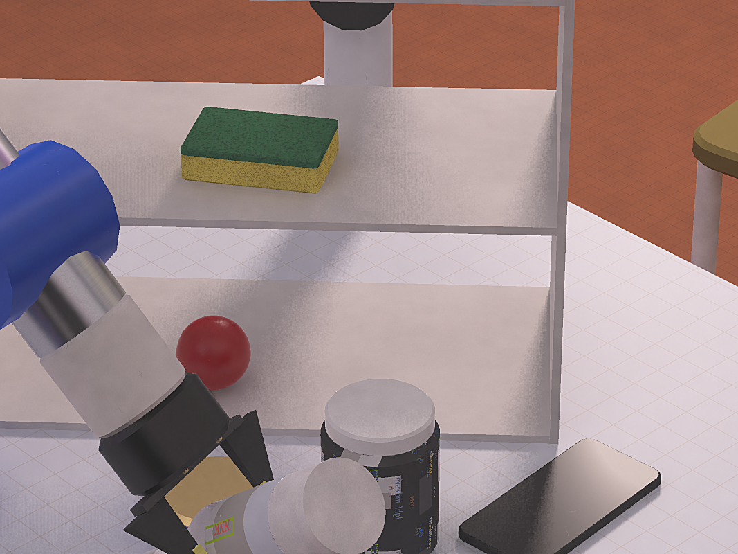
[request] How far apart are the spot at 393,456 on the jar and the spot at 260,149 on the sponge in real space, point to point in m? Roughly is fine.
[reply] They're about 0.3 meters apart.
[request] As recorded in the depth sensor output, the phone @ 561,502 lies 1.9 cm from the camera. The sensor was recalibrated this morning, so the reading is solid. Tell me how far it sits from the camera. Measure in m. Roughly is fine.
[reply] 1.9 cm can't be right. It looks like about 1.9 meters.
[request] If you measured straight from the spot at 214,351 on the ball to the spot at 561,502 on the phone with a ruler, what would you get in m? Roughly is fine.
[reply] I get 0.3 meters.
